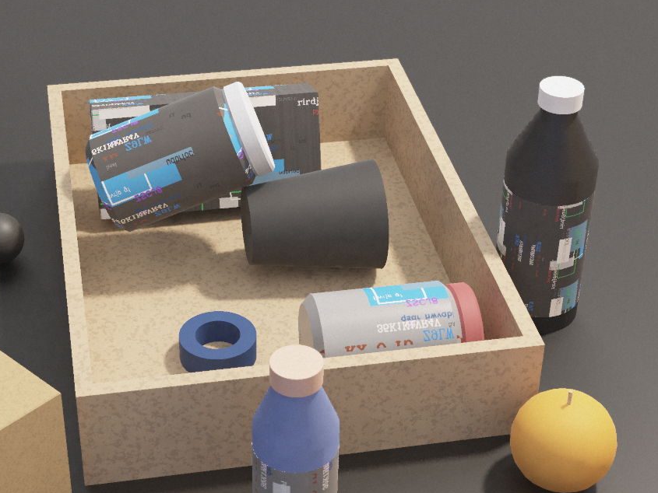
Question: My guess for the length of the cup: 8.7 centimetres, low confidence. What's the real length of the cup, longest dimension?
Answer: It's 11.2 centimetres long.

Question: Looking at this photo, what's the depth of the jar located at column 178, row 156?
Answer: The jar located at column 178, row 156 sits about 104.9 centimetres away.

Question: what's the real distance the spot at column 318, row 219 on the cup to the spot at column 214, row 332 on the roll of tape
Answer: Just about 11.4 centimetres.

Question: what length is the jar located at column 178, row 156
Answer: Around 12.6 centimetres, longest side.

